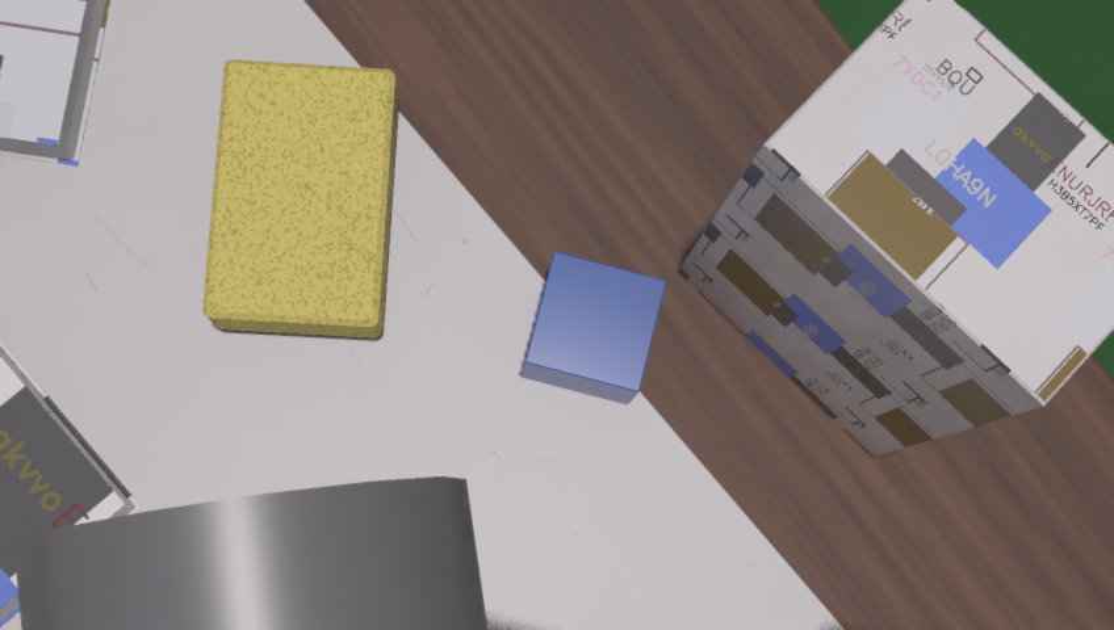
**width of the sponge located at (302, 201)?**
6 cm

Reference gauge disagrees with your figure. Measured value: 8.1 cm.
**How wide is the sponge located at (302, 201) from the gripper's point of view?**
8.1 cm

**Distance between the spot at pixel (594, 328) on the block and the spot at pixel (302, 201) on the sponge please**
14.4 cm

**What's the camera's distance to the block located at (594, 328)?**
70.1 cm

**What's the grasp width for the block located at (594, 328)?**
5.2 cm

